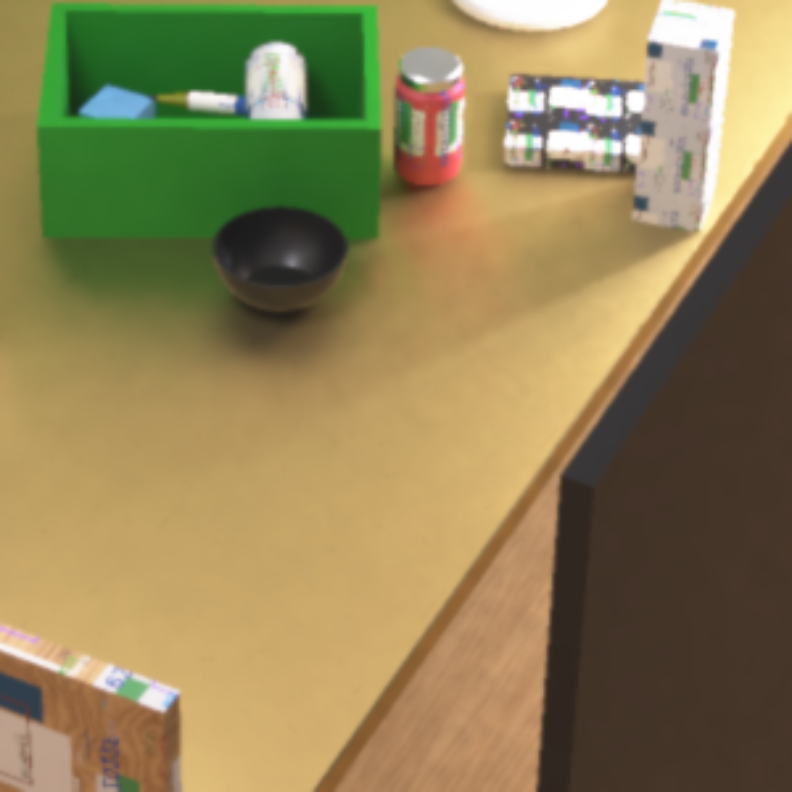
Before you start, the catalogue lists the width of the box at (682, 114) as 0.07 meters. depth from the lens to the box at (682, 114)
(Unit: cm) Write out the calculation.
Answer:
True size = 7.0 cm (your figure)
Edge pixels: (643, 111), (719, 119)
Apparent size = sqrt((719 - 643)^2 + (119 - 111)^2) = 76 px
Focal length ≈ 3130 px
Depth = focal length * true size / apparent size = 3130 * 7.0 / 76 = 288.3 cm
